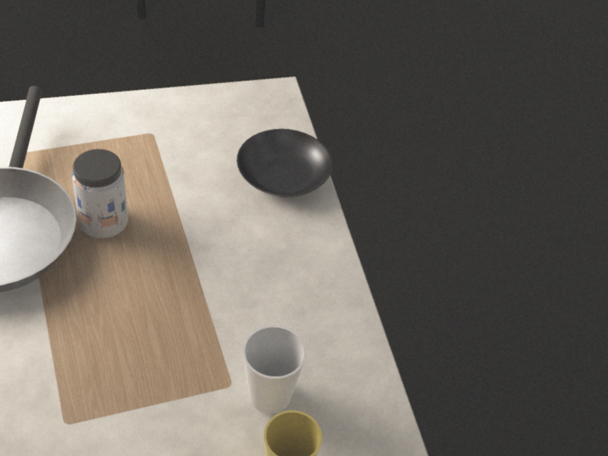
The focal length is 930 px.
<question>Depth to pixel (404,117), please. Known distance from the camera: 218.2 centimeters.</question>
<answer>218.2 centimeters</answer>
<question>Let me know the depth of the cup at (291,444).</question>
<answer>94.4 centimeters</answer>
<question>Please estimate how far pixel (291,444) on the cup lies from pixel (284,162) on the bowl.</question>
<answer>43.6 centimeters</answer>
